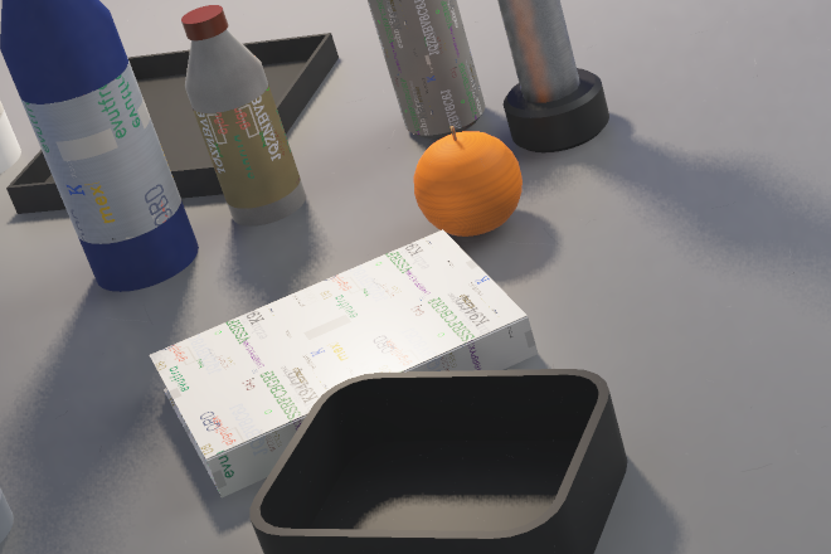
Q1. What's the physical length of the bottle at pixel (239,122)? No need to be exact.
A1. 16 centimeters

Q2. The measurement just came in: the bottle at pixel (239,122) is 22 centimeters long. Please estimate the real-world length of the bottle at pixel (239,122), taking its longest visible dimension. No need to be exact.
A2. 22 centimeters

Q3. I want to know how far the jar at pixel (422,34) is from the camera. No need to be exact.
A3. 181 centimeters

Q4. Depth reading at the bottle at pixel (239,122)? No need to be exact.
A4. 174 centimeters

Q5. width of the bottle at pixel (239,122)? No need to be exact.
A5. 7 centimeters

